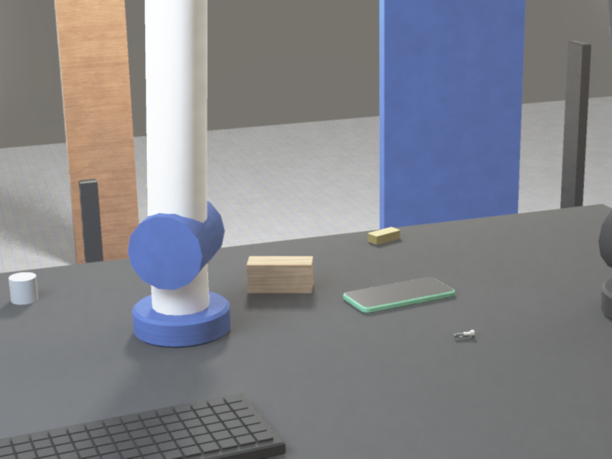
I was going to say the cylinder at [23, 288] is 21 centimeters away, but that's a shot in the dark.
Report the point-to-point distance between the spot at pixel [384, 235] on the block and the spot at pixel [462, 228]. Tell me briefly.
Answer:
Roughly 14.9 centimeters.
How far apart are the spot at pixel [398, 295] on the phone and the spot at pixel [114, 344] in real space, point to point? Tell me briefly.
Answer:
Somewhere around 39.1 centimeters.
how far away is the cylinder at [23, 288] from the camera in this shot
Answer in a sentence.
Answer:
The cylinder at [23, 288] sits about 159.7 centimeters away.
